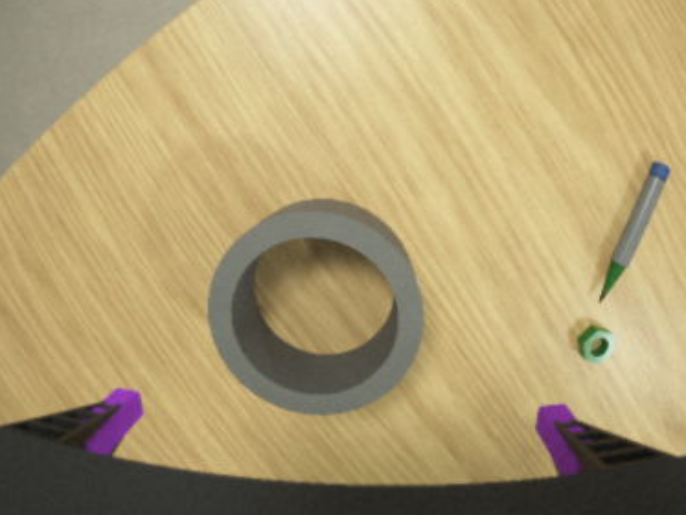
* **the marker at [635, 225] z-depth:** 245 millimeters.
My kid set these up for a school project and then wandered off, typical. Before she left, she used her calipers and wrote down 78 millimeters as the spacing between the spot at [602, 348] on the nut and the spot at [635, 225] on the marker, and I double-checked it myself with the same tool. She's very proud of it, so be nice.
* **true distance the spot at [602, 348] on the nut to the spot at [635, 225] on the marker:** 78 millimeters.
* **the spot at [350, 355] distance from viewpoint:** 282 millimeters.
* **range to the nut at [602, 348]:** 277 millimeters.
